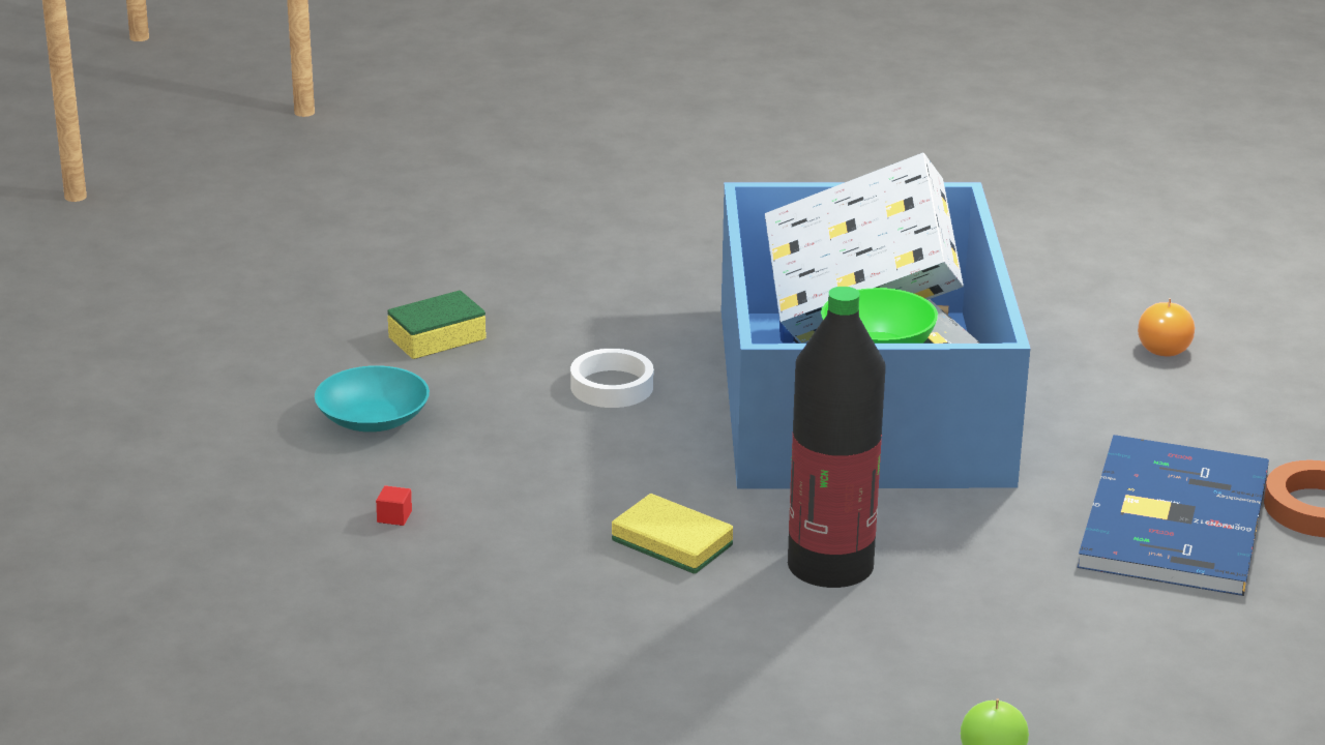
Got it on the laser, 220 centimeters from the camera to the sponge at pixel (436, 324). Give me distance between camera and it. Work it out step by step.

Depth ≈ 220.0 cm (your figure)
Answer: 220.0 cm
